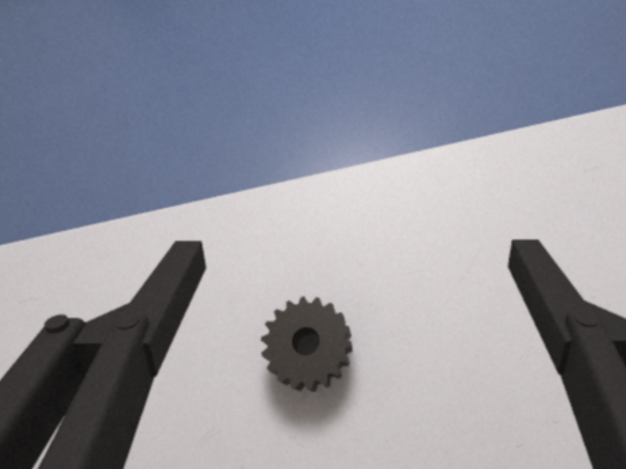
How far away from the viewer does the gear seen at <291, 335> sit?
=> About 0.255 m
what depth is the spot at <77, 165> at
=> About 1.106 m
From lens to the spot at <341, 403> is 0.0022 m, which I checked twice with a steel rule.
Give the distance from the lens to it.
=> About 0.261 m, going by the photo. Is 0.0022 m a typo?
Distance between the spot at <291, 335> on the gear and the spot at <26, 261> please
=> About 0.165 m
